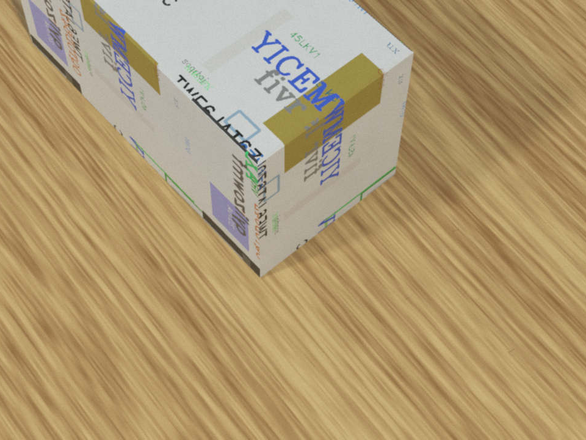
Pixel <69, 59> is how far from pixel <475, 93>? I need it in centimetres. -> 14.5 cm
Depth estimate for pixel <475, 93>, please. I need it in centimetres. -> 45.1 cm
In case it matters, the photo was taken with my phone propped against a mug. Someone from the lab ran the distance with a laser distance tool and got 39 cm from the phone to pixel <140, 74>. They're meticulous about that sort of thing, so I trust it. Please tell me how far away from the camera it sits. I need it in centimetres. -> 39 cm
